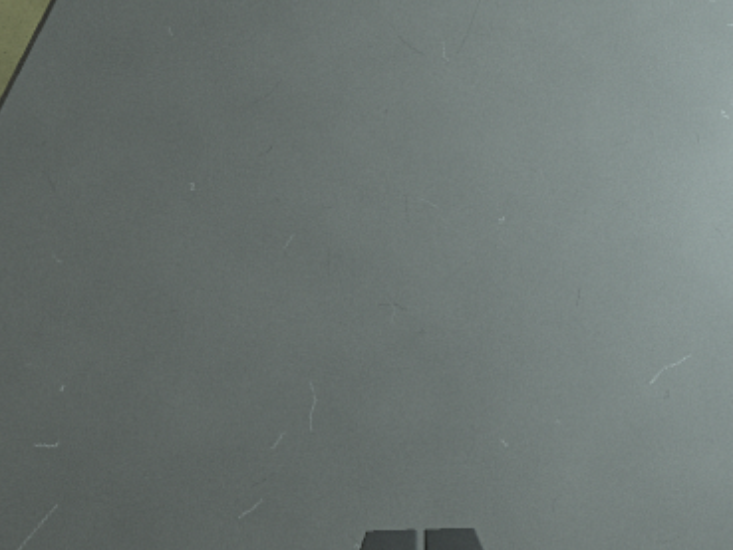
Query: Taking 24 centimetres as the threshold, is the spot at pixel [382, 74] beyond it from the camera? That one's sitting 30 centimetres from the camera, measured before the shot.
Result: Yes.
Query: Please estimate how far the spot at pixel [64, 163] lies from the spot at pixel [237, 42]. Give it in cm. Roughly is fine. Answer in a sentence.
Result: The segment joining the spot at pixel [64, 163] and the spot at pixel [237, 42] has a length of 5 centimetres.
